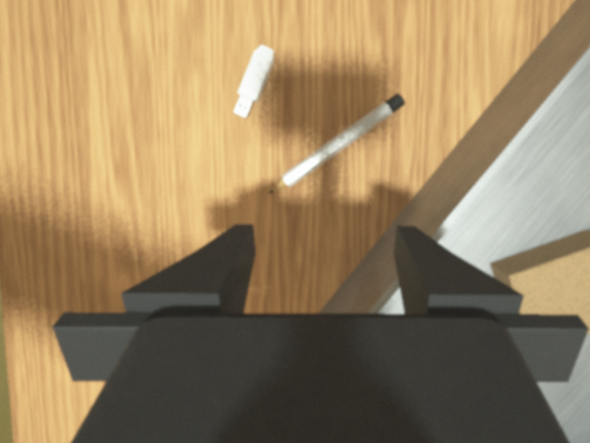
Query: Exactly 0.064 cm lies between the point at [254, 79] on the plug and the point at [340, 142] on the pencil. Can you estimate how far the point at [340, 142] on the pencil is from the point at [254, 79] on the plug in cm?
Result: It looks closer to 7 cm, so I'd double-check that 0.064 cm.
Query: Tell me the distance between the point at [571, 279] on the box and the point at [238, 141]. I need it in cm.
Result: I'd say 23 cm.
